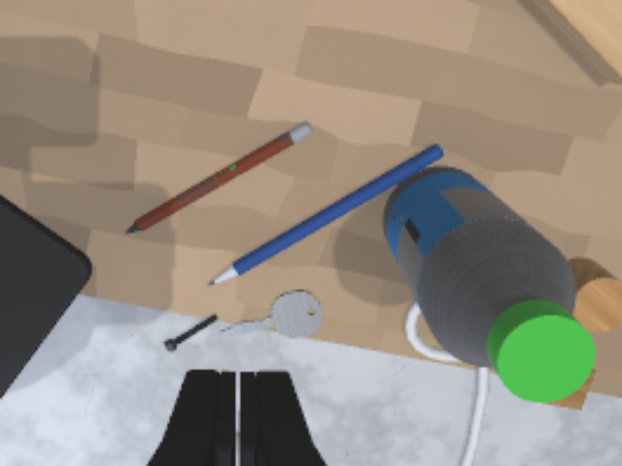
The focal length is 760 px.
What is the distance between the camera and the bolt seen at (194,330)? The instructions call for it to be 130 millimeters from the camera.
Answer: About 407 millimeters.
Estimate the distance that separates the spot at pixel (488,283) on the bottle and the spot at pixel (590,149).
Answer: About 161 millimeters.
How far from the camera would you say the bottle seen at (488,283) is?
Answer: About 266 millimeters.
